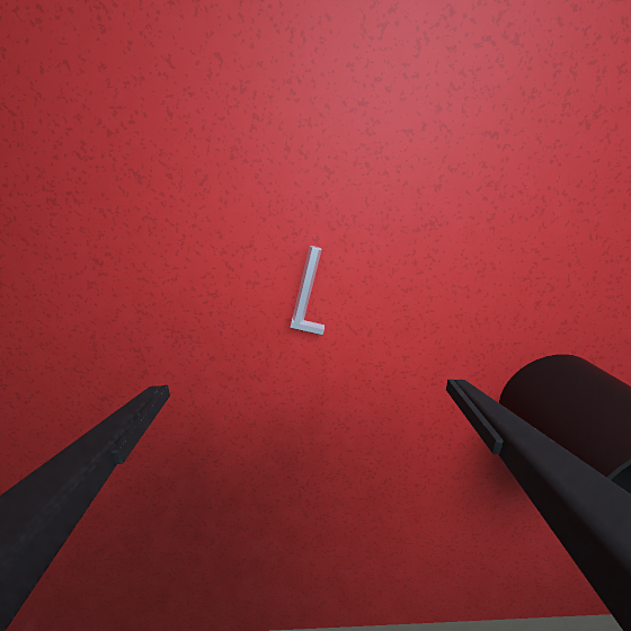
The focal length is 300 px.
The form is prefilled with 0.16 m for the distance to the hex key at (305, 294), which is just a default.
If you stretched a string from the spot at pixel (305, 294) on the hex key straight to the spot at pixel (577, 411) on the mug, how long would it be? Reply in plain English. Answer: Going straight from the spot at pixel (305, 294) on the hex key to the spot at pixel (577, 411) on the mug covers 0.169 m.
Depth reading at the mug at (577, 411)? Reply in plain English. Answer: The z-distance from the camera to the mug at (577, 411) is 0.169 m.
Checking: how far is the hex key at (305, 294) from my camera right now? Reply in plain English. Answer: Measured from the camera, the hex key at (305, 294) is 0.188 m away.
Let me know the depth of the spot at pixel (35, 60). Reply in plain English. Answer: The camera is separated from the spot at pixel (35, 60) by 0.151 m.
